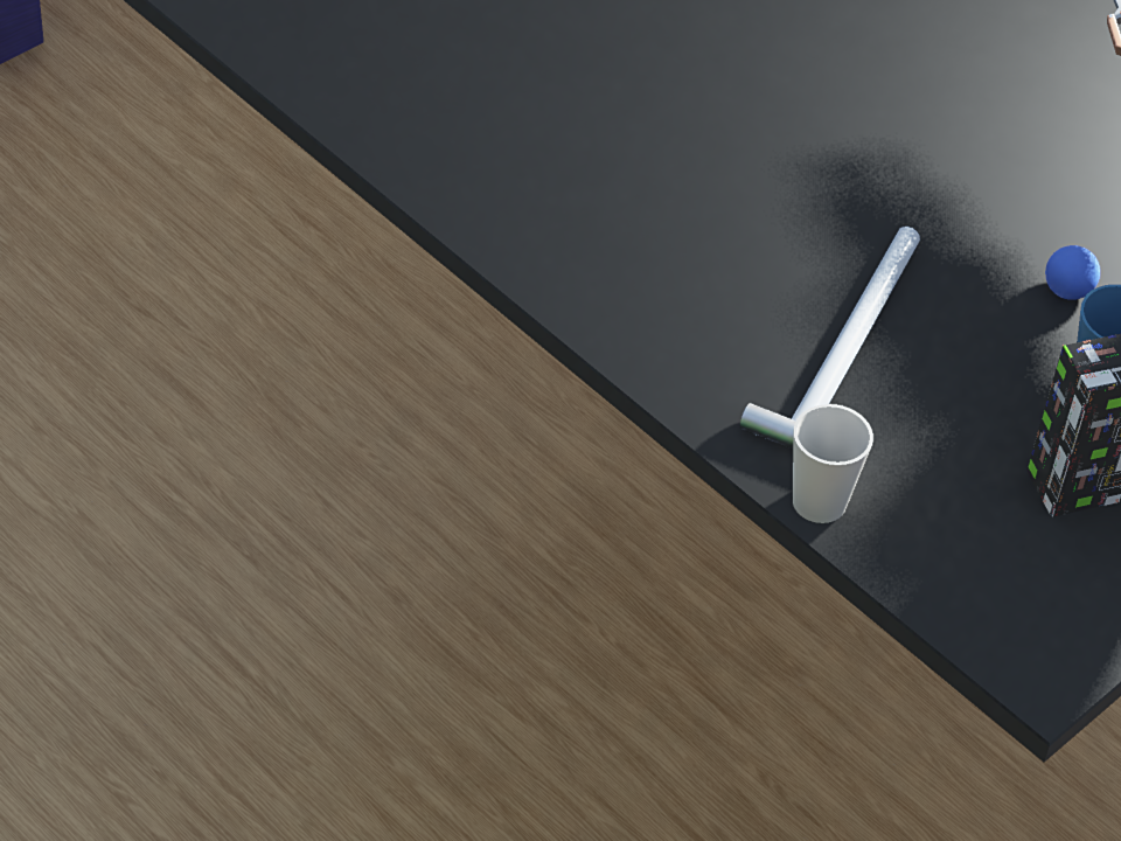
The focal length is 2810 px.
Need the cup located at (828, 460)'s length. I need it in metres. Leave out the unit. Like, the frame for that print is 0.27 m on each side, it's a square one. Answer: 0.11
